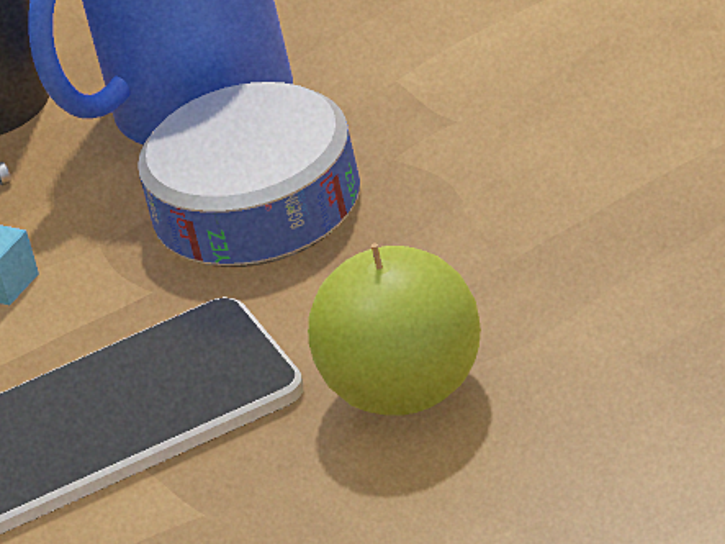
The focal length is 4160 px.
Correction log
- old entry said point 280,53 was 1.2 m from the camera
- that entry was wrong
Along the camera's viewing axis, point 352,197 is 1.7 m out.
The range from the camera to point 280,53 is 1.7 m.
